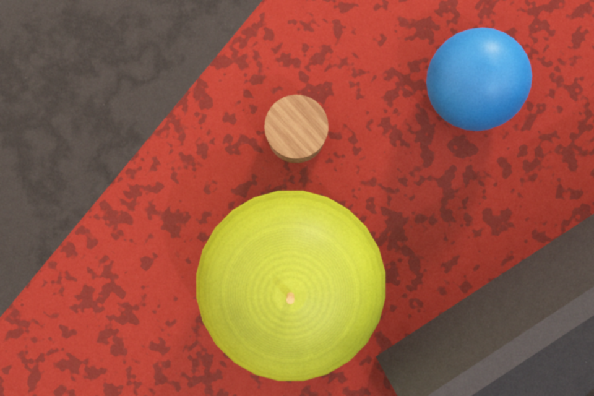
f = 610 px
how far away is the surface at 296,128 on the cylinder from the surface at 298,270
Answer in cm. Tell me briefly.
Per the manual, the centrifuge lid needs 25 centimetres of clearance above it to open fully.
They're about 6.9 cm apart.
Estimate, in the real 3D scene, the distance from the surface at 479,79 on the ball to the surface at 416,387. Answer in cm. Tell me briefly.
It comes to 11.9 cm.
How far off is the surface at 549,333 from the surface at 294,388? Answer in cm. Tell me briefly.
Approximately 12 cm.
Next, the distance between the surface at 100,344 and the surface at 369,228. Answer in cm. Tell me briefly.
Just about 13.4 cm.
